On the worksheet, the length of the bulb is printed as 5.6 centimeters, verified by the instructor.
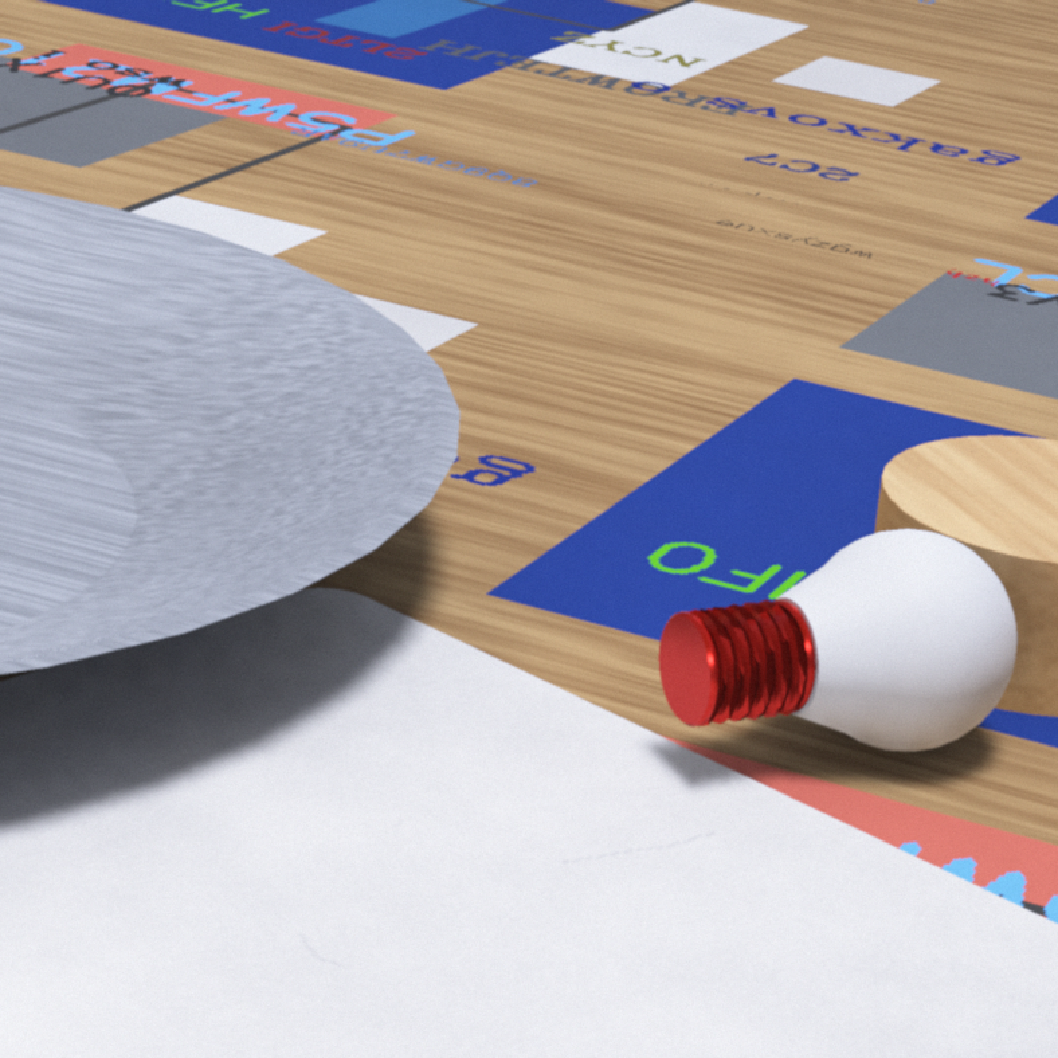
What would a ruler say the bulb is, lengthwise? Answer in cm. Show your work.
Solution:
Actual span ≈ 5.6 cm, as given
There's nothing to calculate: the length is 5.6 cm.
